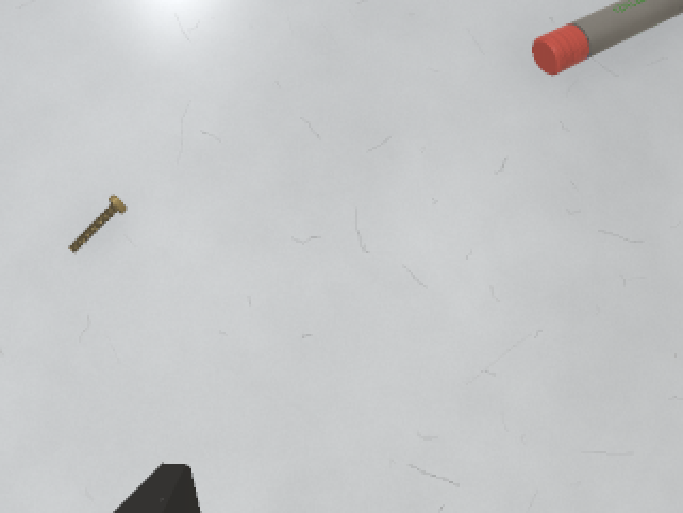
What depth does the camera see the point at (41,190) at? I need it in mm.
The point at (41,190) has a depth from the camera of 196 mm.
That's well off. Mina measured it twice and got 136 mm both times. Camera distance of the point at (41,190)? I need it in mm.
Seen from the camera, the point at (41,190) lies at a depth of 136 mm.
